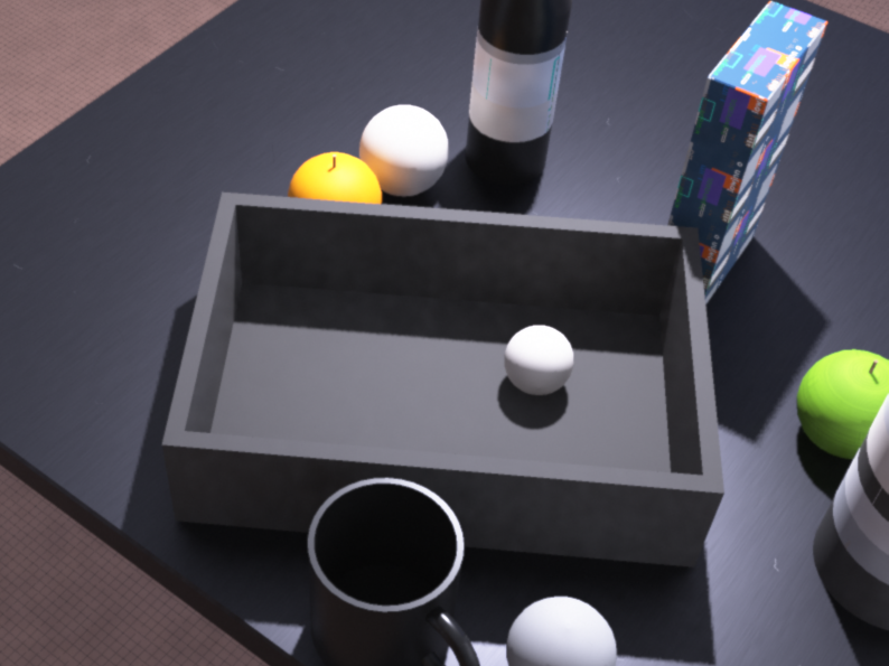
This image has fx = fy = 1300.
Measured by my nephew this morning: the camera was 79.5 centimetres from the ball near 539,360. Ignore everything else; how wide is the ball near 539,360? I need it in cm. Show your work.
Depth = 79.5 cm (your figure)
Endpoints: (504, 360), (572, 360)
Apparent size = 572 - 504 = 68 px
Actual size = depth * apparent size / focal length = 79.5 * 68 / 1300 = 4.2 cm
